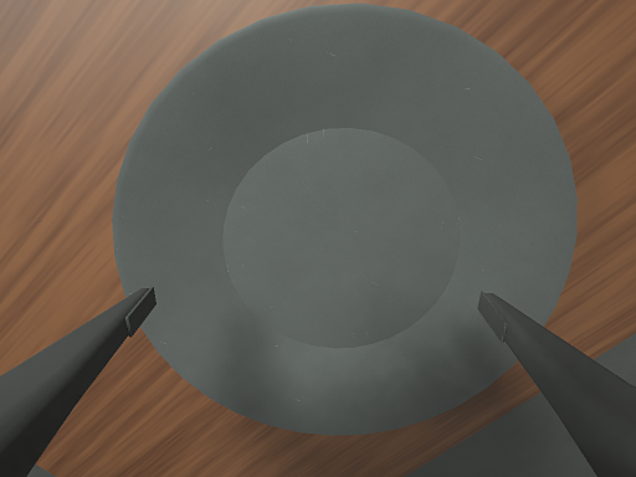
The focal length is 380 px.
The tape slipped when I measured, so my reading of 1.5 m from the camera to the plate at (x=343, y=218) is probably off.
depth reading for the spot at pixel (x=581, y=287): 0.19 m.
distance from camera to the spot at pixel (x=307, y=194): 0.17 m.
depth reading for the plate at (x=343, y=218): 0.17 m.
